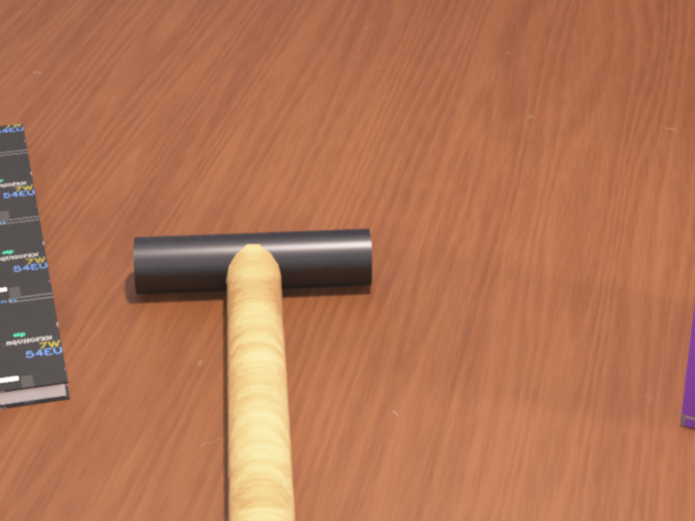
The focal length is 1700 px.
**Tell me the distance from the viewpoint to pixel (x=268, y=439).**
26.1 inches

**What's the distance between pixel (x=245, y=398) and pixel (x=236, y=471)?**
1.7 inches

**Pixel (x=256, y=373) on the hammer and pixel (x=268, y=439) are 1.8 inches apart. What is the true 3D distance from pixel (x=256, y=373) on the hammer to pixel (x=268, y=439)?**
1.8 inches

